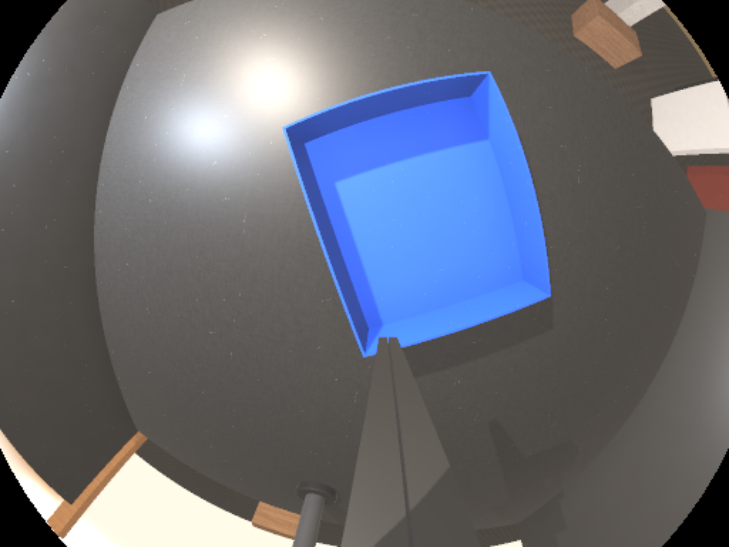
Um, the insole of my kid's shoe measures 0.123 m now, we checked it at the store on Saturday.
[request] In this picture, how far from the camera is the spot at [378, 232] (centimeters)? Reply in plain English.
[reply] Its depth is about 25.9 centimeters.
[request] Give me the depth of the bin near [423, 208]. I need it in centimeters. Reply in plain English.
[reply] Its depth is about 24.9 centimeters.
